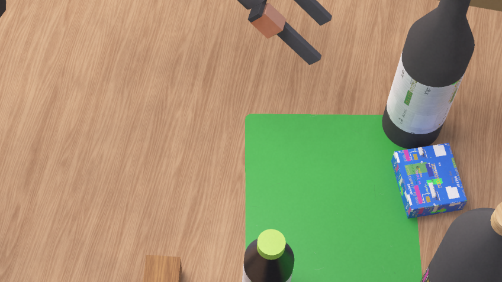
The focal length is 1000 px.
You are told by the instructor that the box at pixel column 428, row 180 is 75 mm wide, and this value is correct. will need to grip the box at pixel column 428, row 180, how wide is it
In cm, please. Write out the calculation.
Actual size = 7.5 cm (given)
There's nothing to calculate: the width is 7.5 cm.
